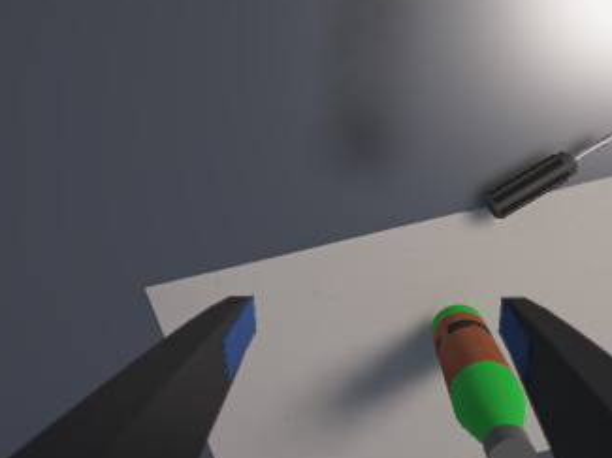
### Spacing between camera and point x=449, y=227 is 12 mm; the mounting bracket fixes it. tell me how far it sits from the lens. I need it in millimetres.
About 391 mm, going by the photo. Is 12 mm a typo?

